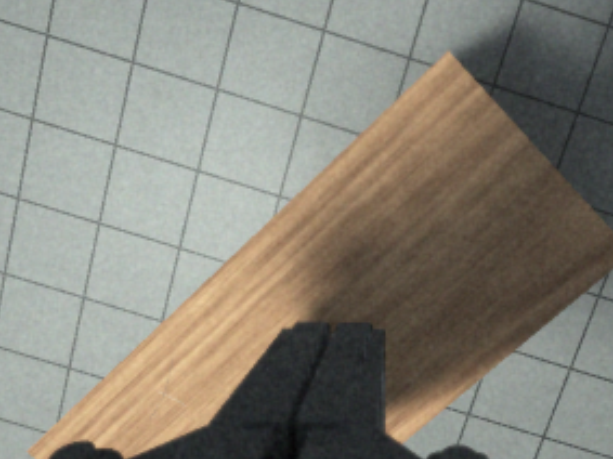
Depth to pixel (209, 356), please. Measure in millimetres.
125 mm.
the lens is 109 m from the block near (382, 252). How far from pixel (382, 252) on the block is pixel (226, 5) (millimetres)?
75 mm.
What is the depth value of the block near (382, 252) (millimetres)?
109 m can't be right. It looks like about 109 mm.
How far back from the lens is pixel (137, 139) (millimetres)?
156 mm.
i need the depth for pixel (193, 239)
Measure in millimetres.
160 mm.
